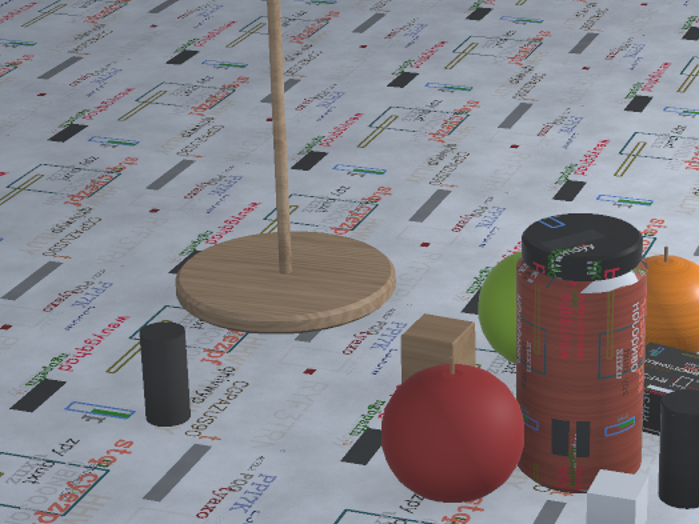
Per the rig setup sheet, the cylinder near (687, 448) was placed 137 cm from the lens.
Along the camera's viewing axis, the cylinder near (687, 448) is 137 cm out.
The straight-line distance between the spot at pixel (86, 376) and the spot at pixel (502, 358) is 32 cm.
